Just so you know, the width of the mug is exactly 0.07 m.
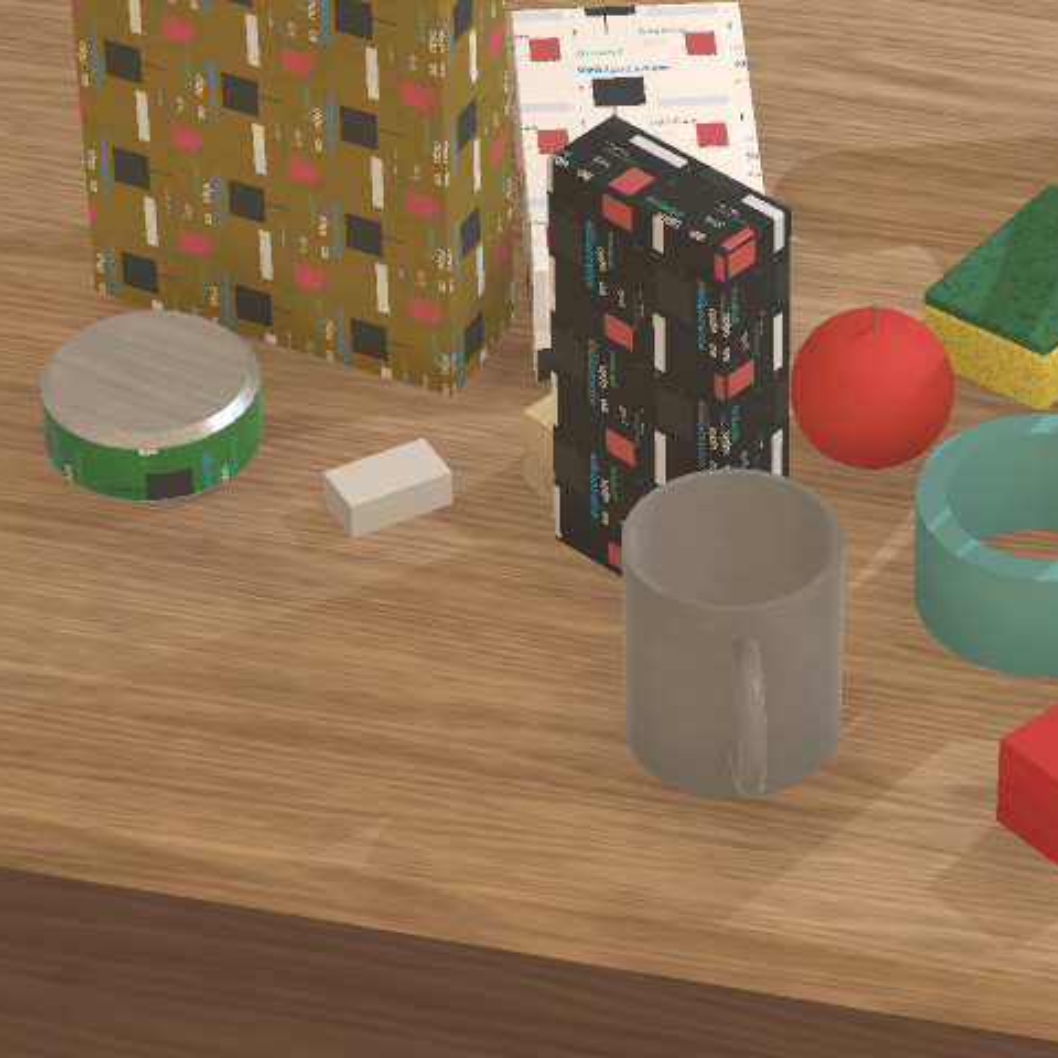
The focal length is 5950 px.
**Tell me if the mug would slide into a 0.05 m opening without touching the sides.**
No

